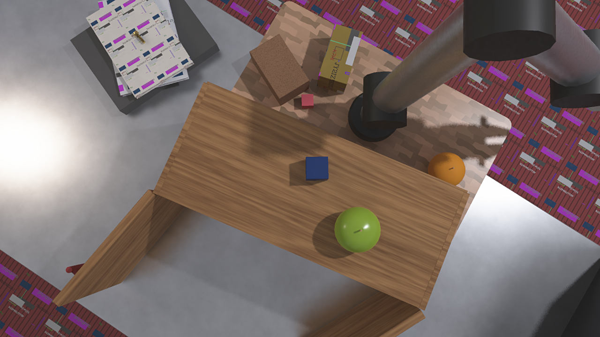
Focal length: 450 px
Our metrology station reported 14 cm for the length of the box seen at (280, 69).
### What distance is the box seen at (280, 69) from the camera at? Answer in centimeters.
about 103 cm

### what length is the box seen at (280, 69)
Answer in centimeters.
14 cm

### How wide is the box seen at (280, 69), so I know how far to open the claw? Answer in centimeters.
about 8.6 cm

